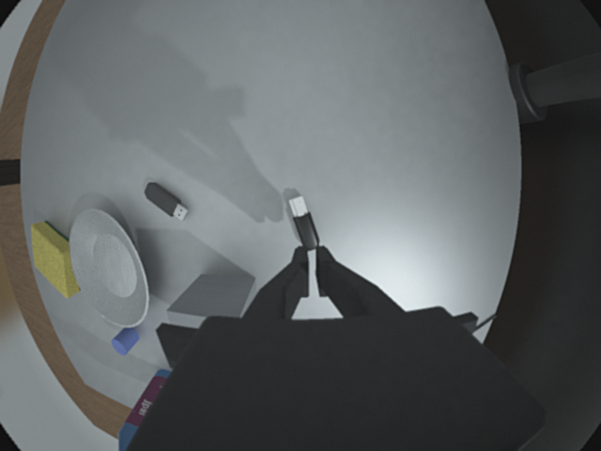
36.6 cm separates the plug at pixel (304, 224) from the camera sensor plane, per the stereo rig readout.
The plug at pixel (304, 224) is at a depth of 36.6 cm.
